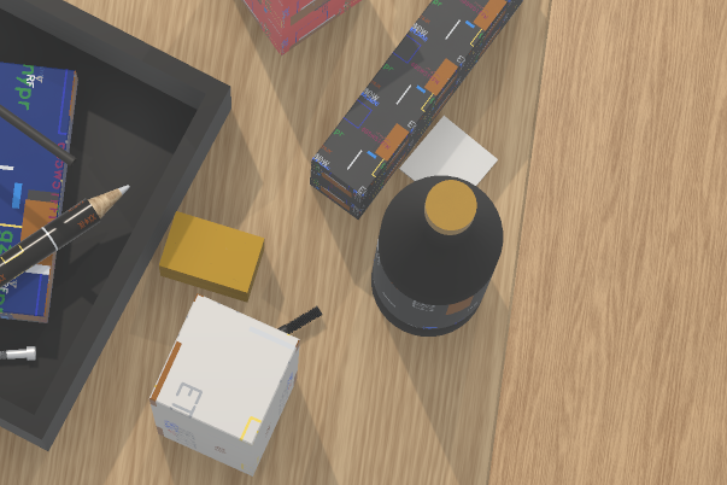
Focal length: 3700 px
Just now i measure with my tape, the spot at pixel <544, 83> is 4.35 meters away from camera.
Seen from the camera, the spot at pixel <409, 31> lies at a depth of 3.11 meters.
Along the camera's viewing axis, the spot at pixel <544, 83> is 4.35 meters out.
